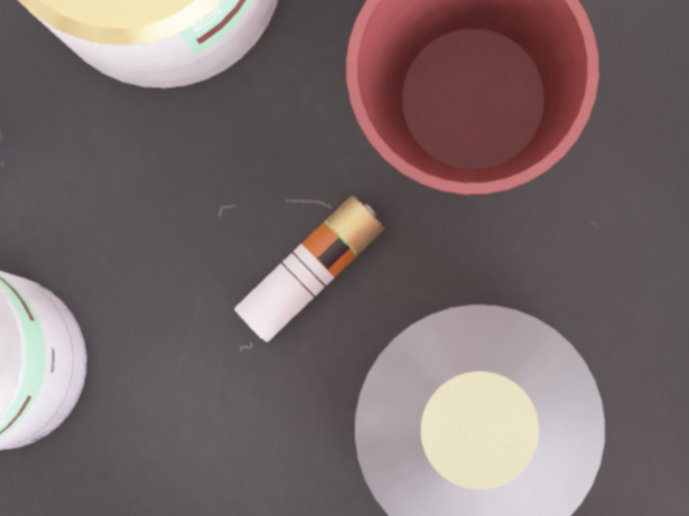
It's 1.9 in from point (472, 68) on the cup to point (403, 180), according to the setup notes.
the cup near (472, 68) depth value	41.7 in
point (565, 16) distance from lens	38.5 in
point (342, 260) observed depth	41.3 in
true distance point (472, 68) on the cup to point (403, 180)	1.9 in
